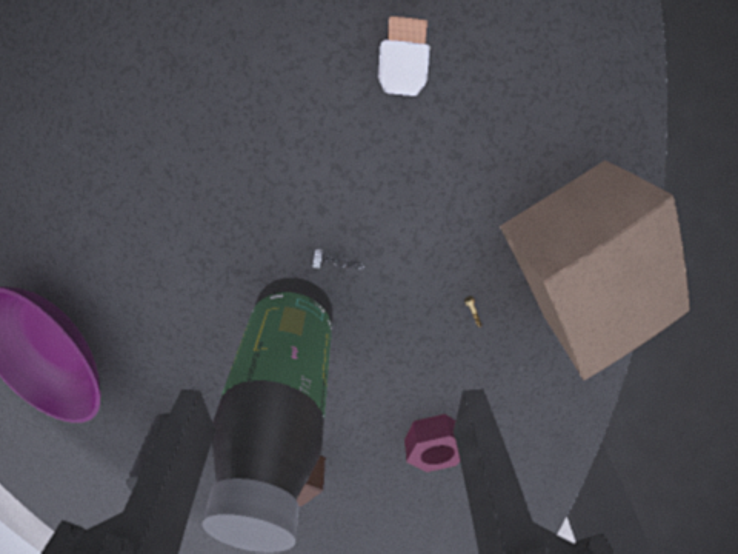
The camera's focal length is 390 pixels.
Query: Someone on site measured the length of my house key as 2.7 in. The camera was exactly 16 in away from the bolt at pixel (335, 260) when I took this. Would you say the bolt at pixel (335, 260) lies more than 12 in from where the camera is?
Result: yes
